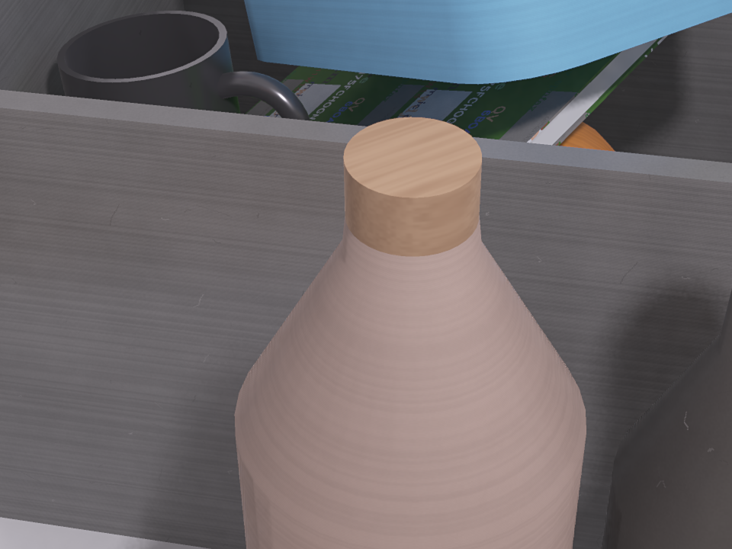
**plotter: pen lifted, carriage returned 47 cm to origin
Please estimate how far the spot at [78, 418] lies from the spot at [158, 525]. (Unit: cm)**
7 cm.

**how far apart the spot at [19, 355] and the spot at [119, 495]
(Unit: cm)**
8 cm.

